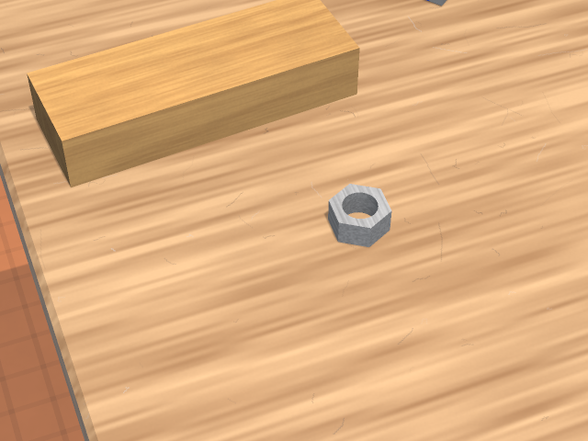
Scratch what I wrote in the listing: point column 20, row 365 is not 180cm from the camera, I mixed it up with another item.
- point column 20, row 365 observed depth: 147cm
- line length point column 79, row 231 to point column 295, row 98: 8cm
